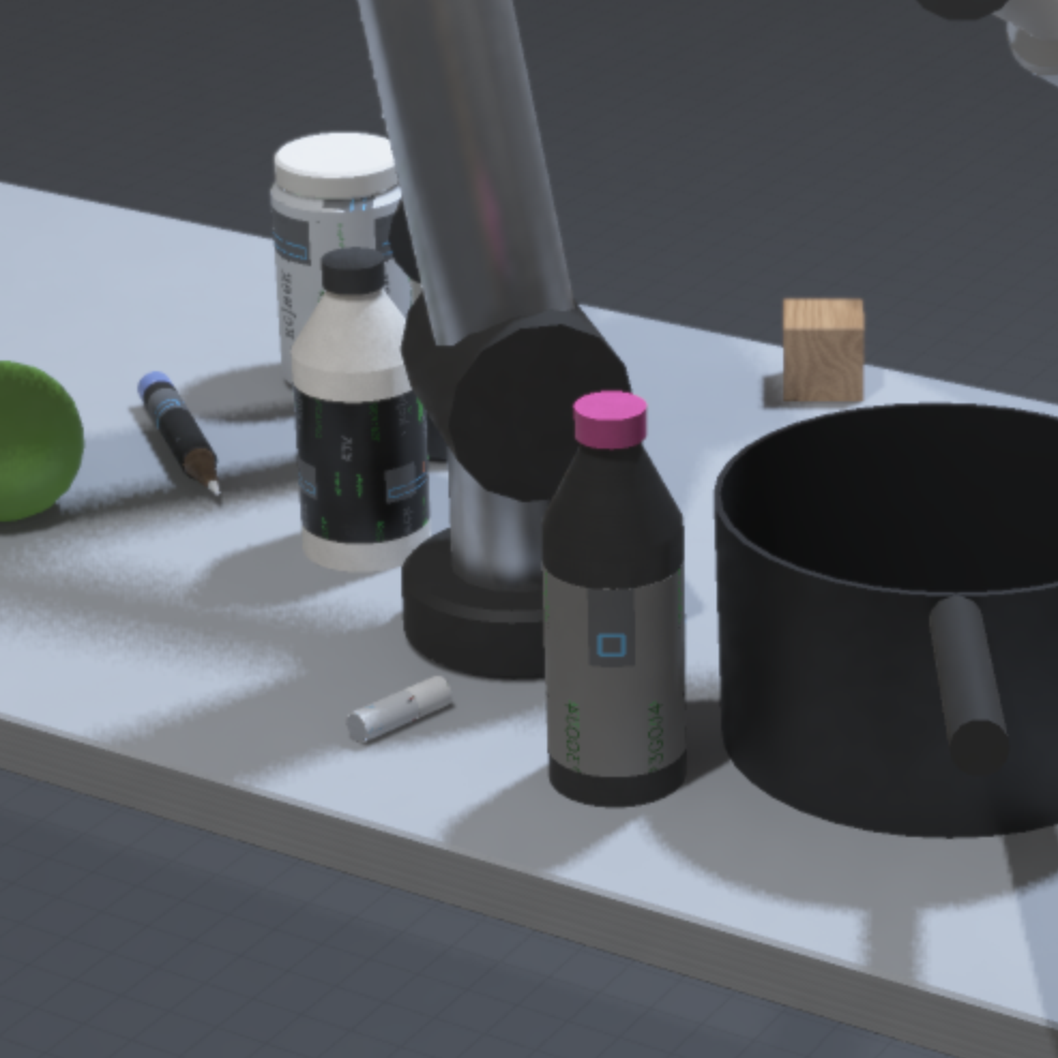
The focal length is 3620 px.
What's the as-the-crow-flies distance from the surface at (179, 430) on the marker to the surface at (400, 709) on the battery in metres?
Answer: Approximately 0.3 m.
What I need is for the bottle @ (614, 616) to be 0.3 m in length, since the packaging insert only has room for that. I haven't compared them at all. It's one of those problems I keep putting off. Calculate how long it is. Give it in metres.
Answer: 0.2 m.
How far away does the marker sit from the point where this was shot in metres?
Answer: Maybe 1.9 m.
